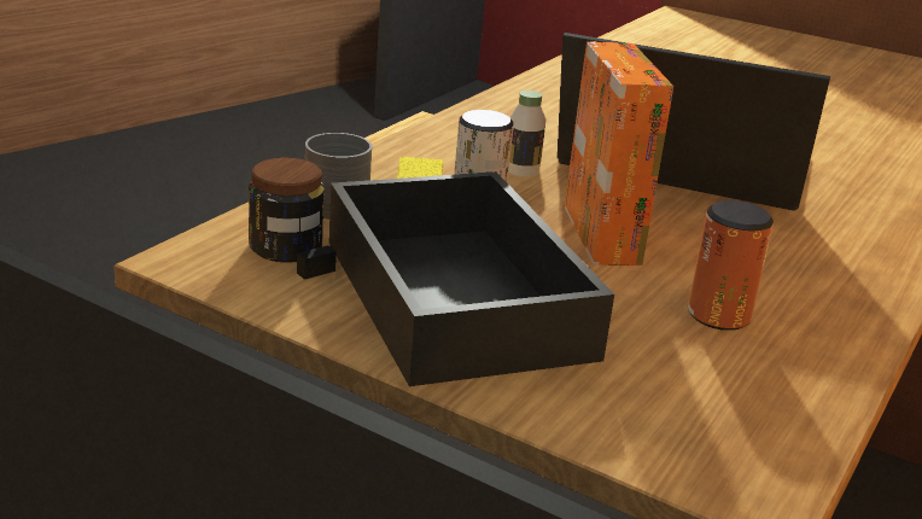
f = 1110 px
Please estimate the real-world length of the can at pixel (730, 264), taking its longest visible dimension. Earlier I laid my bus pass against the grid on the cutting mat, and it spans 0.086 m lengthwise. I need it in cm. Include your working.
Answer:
Distance from the camera ≈ 114.0 cm
Edges: (715, 327), (743, 202)
Apparent size = √((743 - 715)² + (327 - 202)²) = 128 px
Actual size = distance from the camera × apparent size / focal length = 114.0 × 128 / 1110 = 13.1 cm
